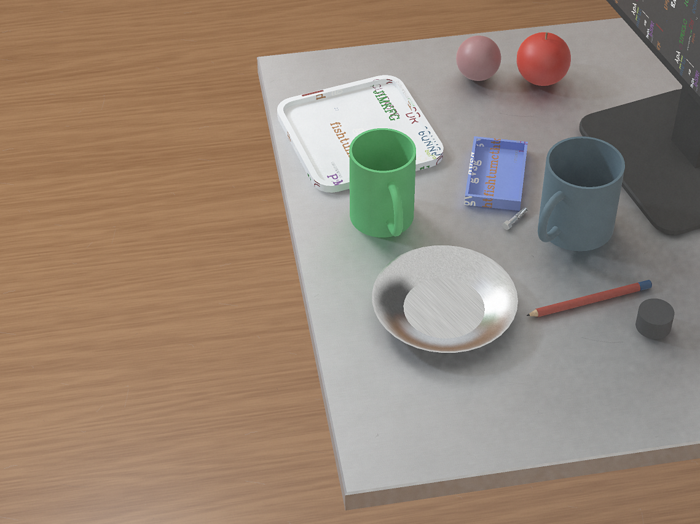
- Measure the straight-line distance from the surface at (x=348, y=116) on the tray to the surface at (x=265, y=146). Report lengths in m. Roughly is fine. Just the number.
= 1.1
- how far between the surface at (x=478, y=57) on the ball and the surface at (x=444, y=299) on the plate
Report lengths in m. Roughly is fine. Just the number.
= 0.4
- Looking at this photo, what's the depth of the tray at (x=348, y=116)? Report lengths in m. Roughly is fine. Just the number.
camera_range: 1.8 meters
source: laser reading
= 1.8
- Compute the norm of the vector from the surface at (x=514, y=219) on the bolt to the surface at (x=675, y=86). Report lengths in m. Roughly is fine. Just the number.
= 0.3
